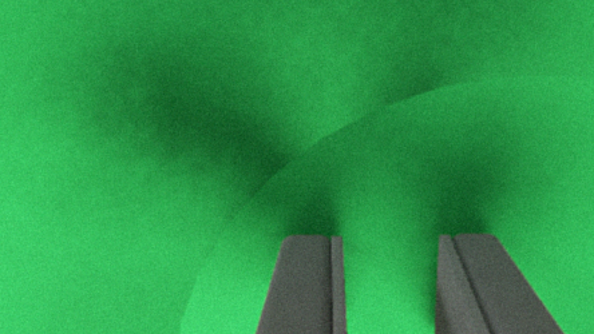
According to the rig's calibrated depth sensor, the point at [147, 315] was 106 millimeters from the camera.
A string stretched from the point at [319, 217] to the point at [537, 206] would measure 35 millimeters.
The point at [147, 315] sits 106 millimeters from the camera.
